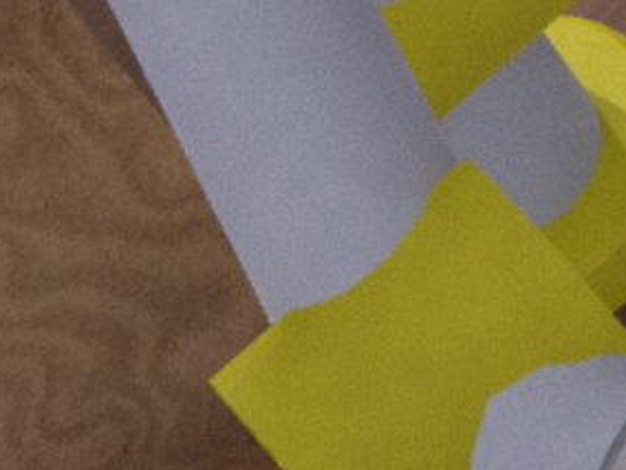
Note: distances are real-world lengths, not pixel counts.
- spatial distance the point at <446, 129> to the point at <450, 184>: 39 cm
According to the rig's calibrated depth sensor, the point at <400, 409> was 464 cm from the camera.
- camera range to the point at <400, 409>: 464 cm
